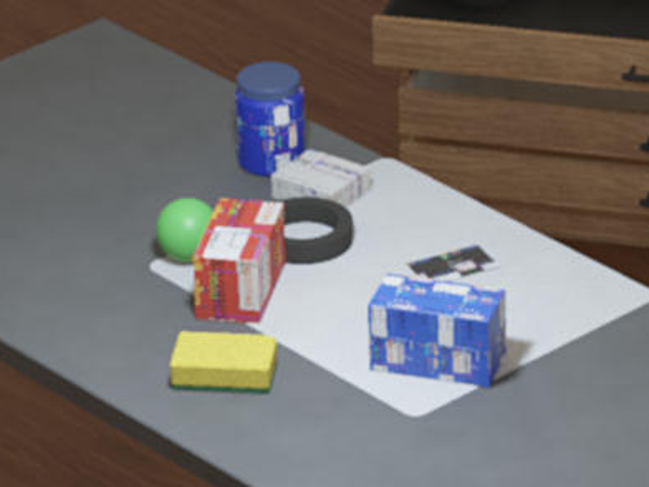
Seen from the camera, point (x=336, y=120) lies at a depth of 676 centimetres.
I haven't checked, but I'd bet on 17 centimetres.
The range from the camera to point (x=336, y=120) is 676 centimetres.
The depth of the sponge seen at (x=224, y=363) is 437 centimetres.
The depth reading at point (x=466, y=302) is 437 centimetres.
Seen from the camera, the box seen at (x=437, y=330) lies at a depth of 436 centimetres.
